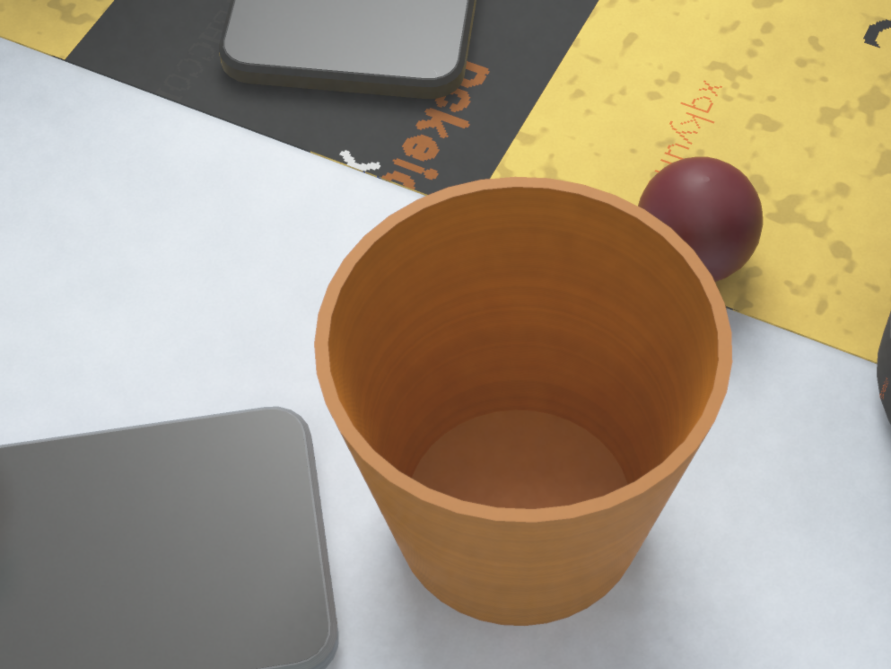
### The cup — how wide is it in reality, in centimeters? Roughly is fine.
9 cm.

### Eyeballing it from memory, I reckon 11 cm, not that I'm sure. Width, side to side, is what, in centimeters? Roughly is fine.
9 cm.

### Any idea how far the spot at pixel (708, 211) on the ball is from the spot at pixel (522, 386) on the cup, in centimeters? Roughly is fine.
7 cm.

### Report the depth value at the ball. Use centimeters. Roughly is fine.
44 cm.

